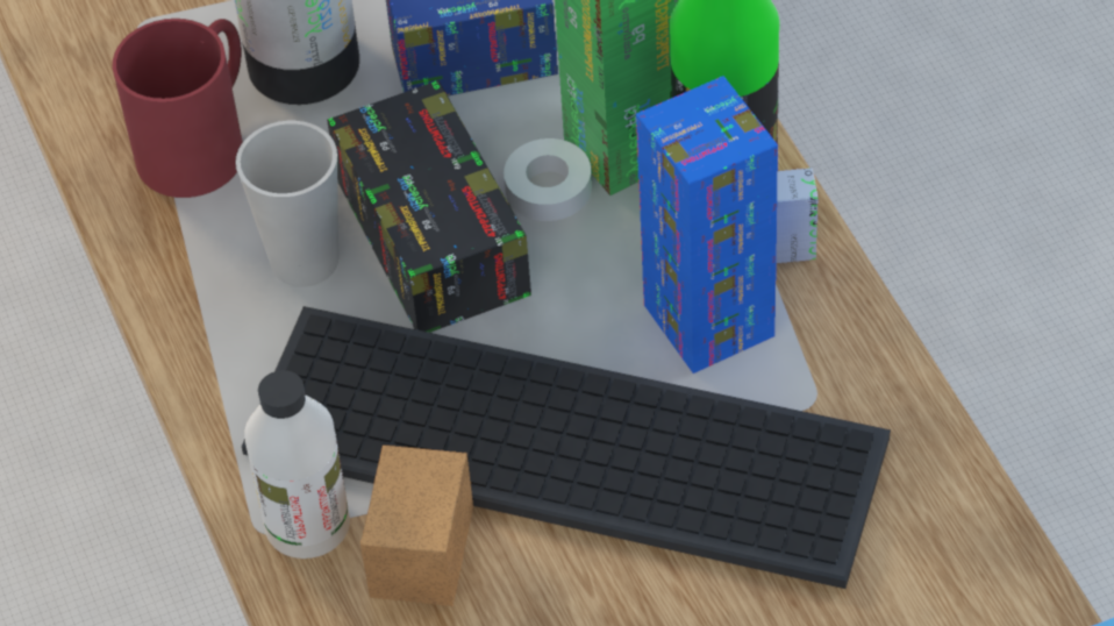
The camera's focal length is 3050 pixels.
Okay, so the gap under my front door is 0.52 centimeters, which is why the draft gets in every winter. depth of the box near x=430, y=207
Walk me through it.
Actual span ~ 10.3 cm
Edges: (367, 239), (491, 174)
Span in pixels = sqrt((491 - 367)**2 + (239 - 174)**2) = 140 px
Depth = focal length * actual span / span in pixels = 3050 * 10.3 / 140 = 224.4 cm
